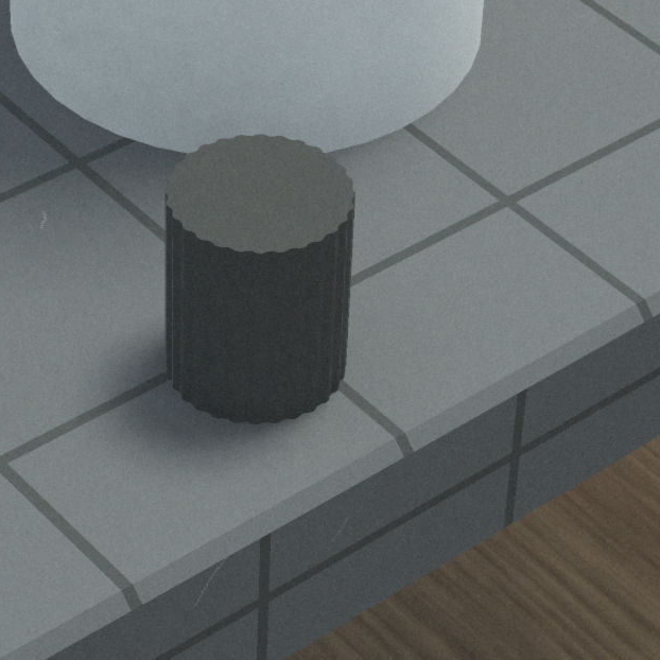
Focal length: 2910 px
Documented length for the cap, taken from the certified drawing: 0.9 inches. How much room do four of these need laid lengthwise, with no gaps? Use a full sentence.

That comes to 3.6 inches.

